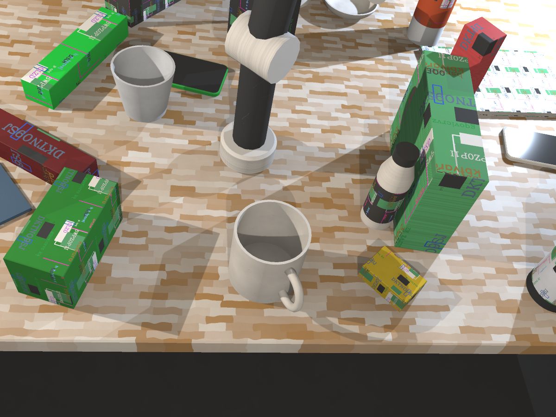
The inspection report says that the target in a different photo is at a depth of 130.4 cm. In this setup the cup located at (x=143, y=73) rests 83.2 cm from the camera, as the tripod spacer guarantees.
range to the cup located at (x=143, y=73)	83.2 cm.
